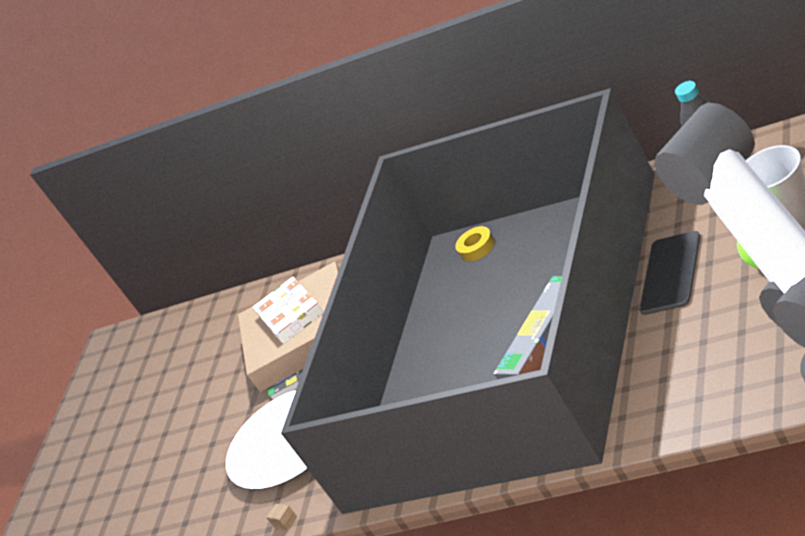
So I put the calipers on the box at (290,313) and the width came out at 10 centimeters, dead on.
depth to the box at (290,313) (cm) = 342
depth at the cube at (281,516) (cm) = 309
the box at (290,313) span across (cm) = 10
